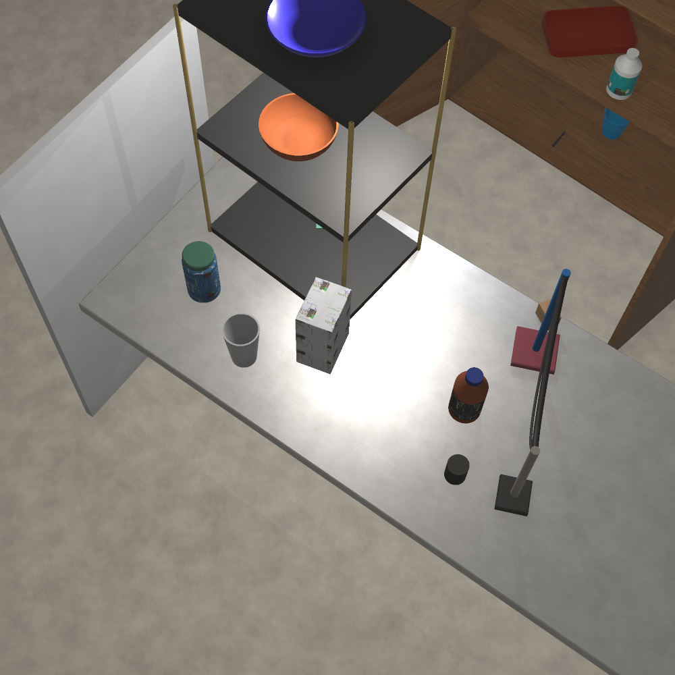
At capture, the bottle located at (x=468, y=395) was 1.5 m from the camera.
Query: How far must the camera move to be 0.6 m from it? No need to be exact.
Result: 0.9 m
